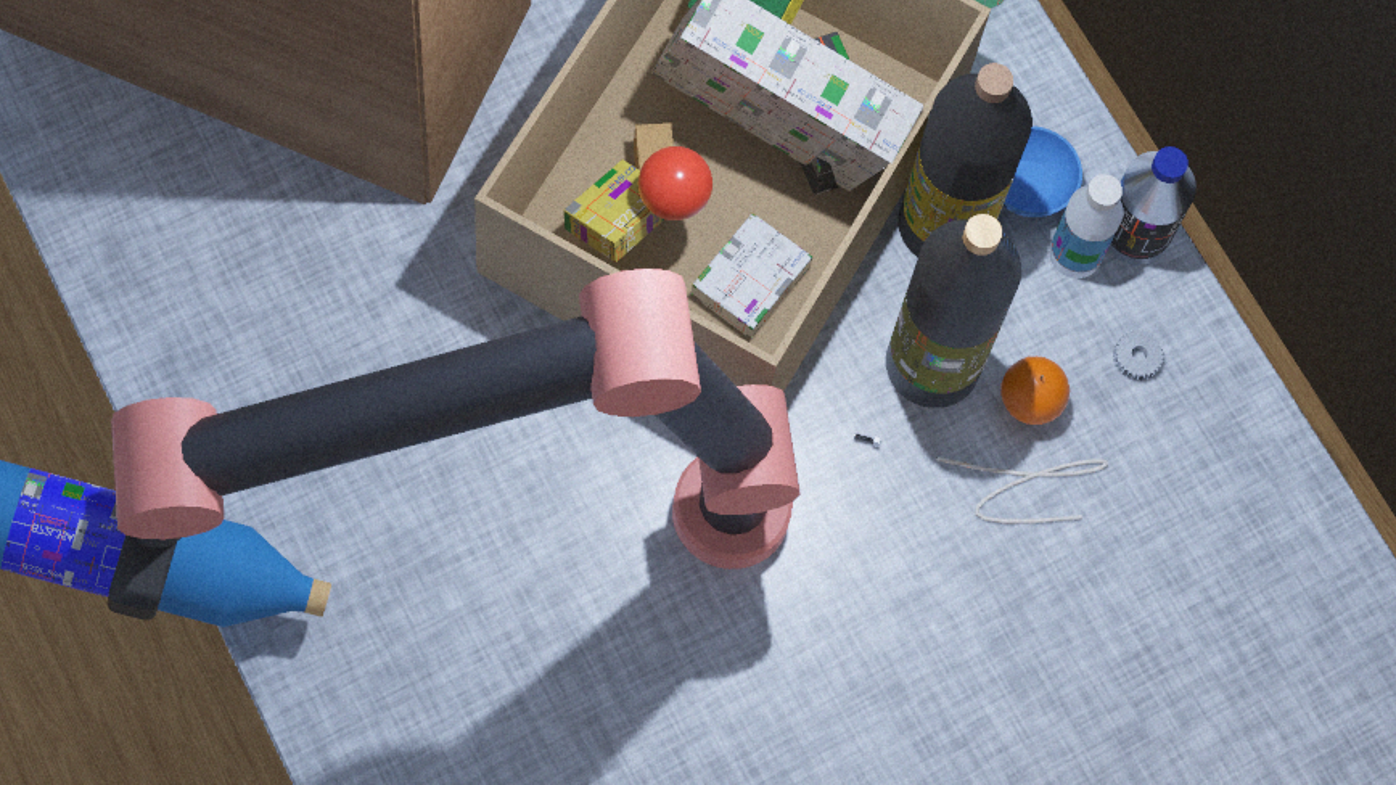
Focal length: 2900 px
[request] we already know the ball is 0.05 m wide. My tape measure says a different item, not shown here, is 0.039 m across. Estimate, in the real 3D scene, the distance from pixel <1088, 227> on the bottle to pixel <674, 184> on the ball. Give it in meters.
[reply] Approx. 0.29 m
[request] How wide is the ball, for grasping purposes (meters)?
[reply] 0.05 m
